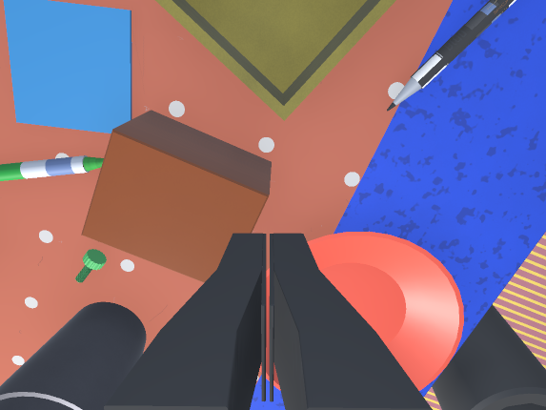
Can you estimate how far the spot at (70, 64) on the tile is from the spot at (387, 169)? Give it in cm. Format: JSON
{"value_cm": 20.2}
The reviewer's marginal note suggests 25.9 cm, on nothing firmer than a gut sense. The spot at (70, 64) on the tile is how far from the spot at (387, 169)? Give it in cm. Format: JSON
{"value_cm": 20.2}
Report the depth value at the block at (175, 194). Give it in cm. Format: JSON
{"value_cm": 20.2}
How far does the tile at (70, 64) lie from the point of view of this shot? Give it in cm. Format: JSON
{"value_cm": 23.9}
